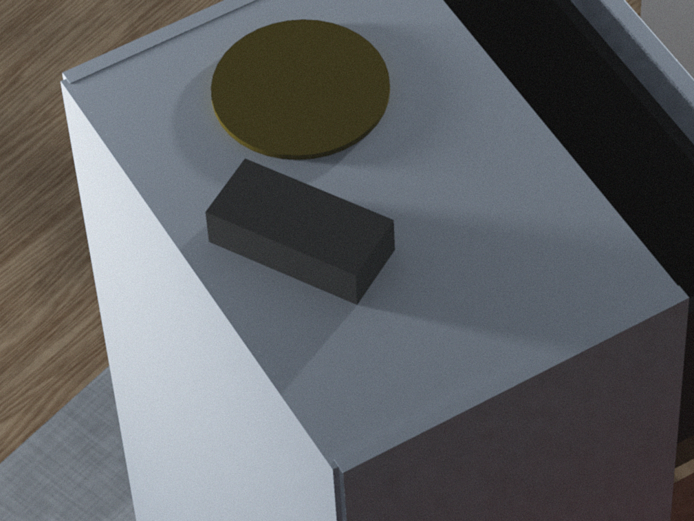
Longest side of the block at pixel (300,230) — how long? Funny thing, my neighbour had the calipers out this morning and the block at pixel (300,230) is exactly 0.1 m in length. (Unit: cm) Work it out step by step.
Real size ≈ 10.0 cm, as given
Answer: 10.0 cm
